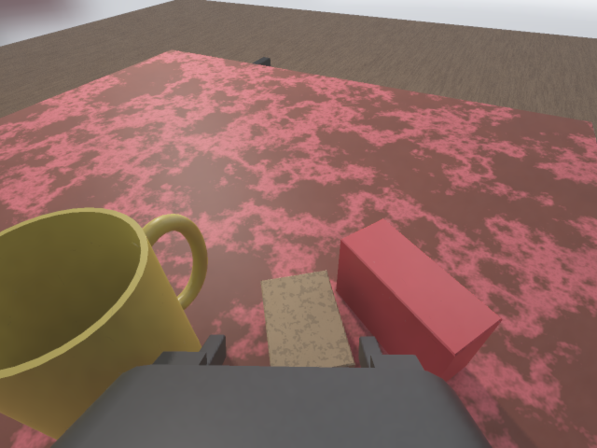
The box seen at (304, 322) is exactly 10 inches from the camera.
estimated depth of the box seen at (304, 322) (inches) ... 10
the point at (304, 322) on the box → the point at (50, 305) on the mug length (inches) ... 7.1
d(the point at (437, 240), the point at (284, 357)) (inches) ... 8.9
